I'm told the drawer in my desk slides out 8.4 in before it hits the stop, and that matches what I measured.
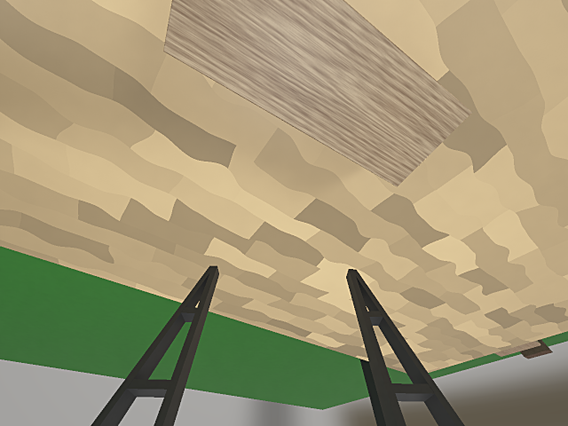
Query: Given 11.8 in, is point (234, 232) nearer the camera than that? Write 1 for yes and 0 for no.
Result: 1
